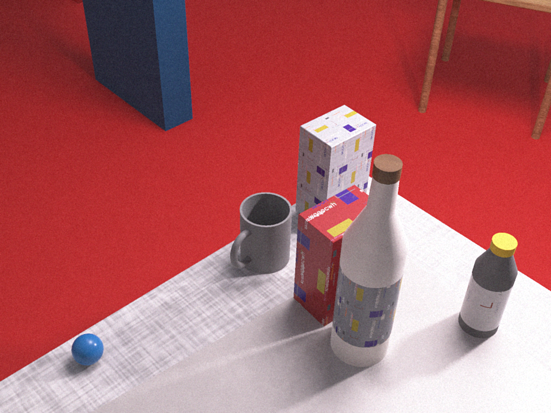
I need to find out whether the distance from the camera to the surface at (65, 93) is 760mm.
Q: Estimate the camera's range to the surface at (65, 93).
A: Approximately 2479mm
